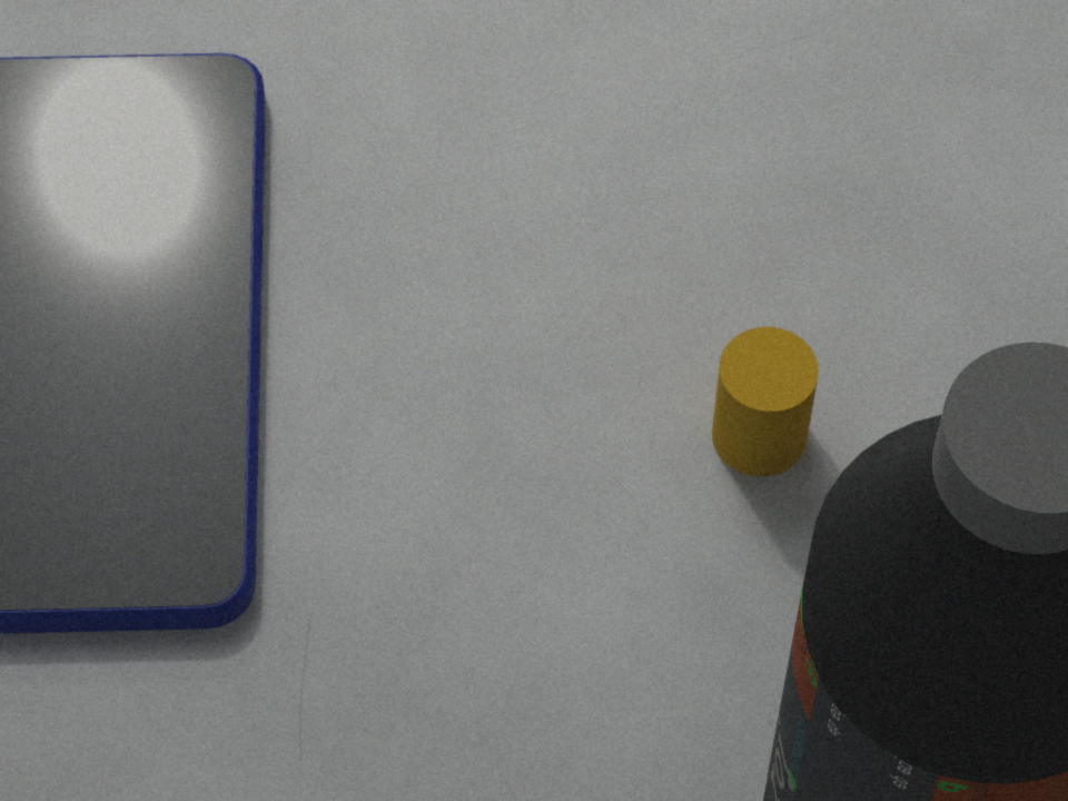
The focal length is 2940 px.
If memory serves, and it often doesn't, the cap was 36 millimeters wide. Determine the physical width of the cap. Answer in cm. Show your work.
Depth ≈ 60.2 cm
Opposite edges: (716, 393), (811, 409)
Size in the image = sqrt((811 - 716)^2 + (409 - 393)^2) = 96 px
True size = depth * size in the image / focal length = 60.2 * 96 / 2940 = 2.0 cm
